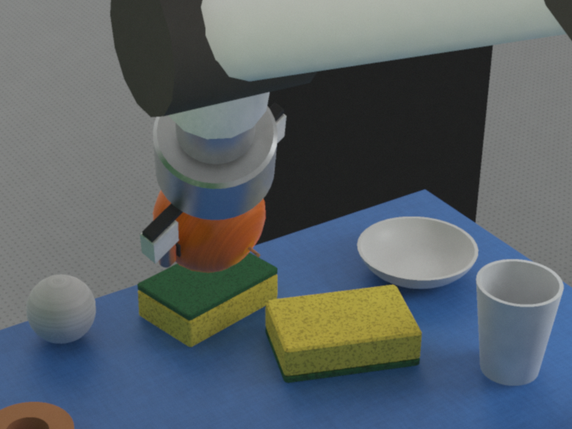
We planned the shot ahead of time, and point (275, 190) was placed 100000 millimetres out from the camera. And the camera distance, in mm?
About 2556 millimetres, going by the photo. Is 100000 millimetres a typo?
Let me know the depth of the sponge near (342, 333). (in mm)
1067 millimetres
